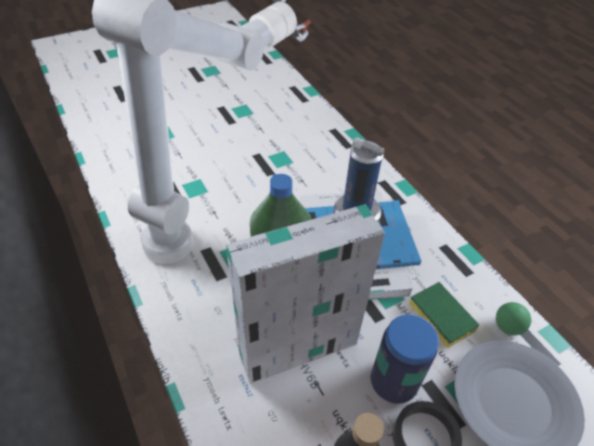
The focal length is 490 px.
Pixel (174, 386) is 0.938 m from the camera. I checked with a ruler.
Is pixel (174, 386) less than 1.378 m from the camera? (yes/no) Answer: yes
